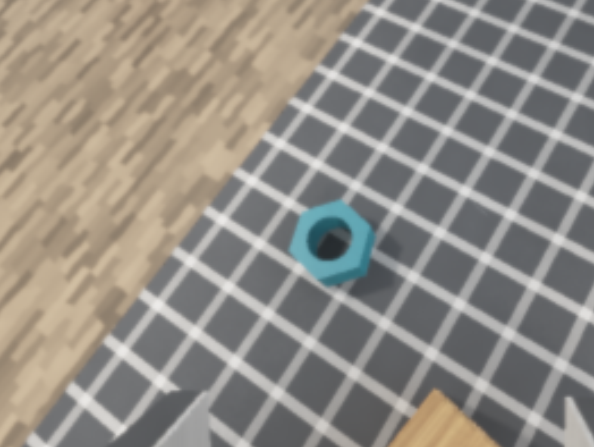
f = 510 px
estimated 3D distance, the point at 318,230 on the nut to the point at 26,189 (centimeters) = 121
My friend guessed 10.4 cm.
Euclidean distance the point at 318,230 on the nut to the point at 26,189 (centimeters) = 121
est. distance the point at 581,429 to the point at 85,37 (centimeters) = 152.4
